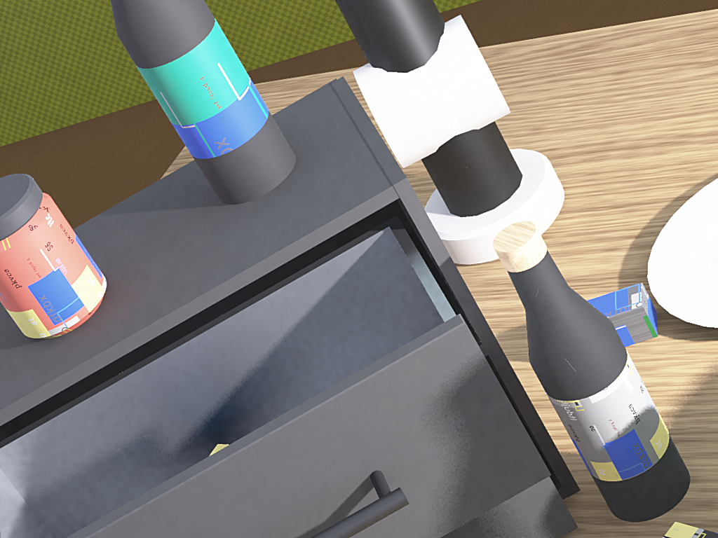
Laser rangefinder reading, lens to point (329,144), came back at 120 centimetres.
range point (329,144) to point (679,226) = 31.8 centimetres.
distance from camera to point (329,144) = 120 centimetres.
